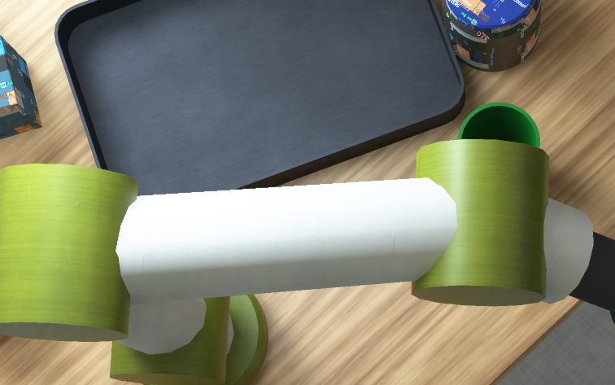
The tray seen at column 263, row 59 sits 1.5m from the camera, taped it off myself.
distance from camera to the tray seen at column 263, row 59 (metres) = 1.5
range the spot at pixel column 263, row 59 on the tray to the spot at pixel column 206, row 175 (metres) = 0.11
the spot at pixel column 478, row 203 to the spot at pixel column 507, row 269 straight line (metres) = 0.045
